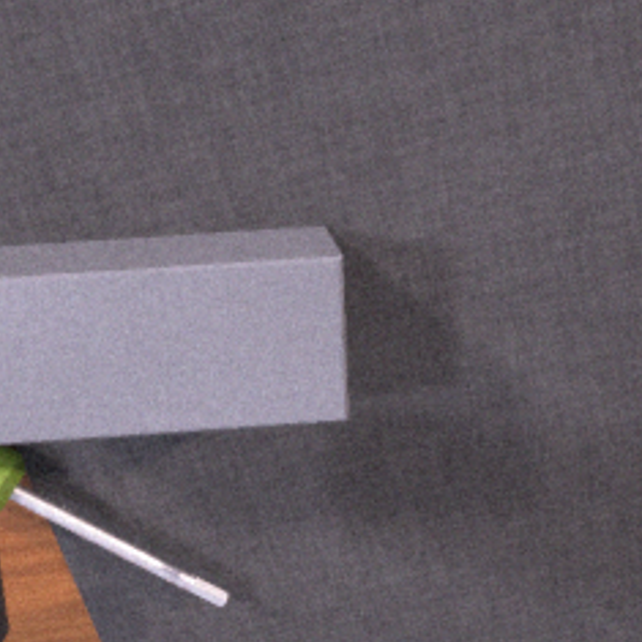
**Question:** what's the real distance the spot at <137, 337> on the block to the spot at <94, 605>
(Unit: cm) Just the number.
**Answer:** 10

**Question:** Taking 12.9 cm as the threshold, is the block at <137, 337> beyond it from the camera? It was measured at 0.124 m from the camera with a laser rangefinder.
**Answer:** No.

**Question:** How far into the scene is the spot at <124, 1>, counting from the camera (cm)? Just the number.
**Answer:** 14.2

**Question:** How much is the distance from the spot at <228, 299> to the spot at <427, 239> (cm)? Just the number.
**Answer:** 5.7

